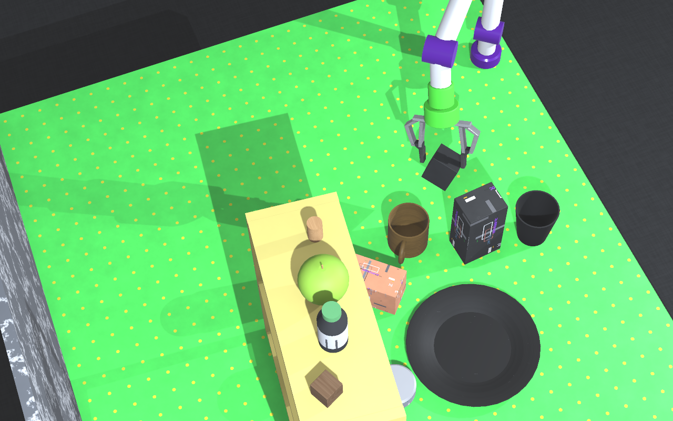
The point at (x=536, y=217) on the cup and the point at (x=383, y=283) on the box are 0.4 meters apart.
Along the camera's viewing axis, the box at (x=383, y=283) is 2.4 meters out.
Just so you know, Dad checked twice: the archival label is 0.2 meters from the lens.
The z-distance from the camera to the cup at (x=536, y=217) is 2.5 meters.
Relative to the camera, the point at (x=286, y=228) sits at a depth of 2 meters.
